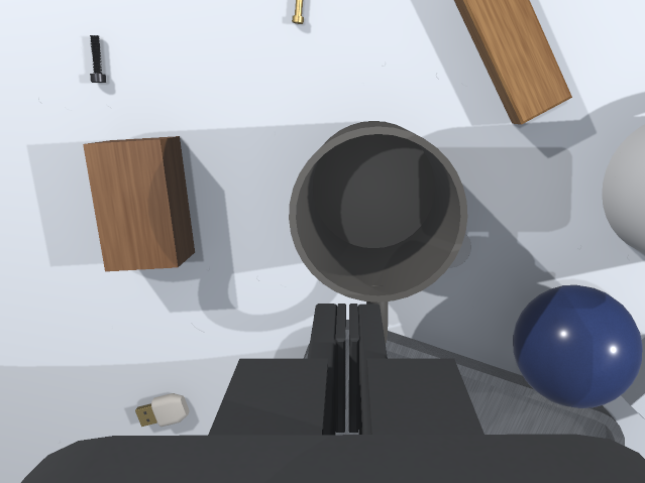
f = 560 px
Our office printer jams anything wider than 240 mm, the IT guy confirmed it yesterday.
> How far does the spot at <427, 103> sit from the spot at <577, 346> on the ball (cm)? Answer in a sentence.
A straight line from the spot at <577, 346> on the ball to the spot at <427, 103> would be 15.1cm long.
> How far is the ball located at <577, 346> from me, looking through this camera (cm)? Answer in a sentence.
In camera coordinates, the ball located at <577, 346> has a depth of 27.1cm.
